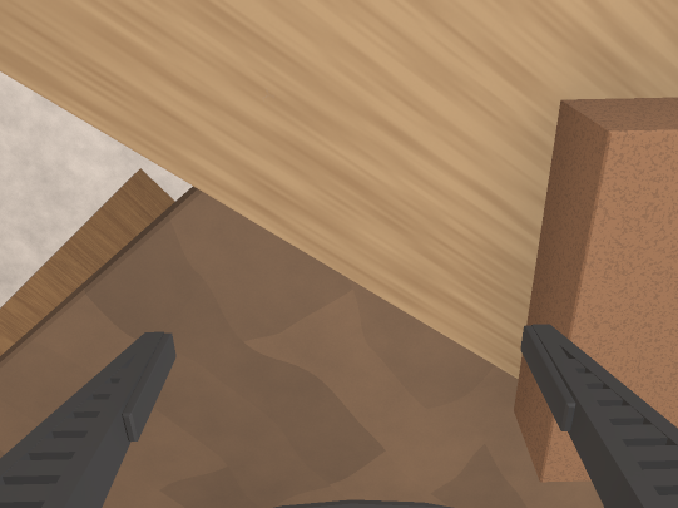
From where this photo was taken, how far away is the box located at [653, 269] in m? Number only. 0.204
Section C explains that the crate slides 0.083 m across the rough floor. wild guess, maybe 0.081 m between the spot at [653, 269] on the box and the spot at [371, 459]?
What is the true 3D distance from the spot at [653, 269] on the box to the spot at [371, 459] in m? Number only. 0.189
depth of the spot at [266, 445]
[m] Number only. 0.317
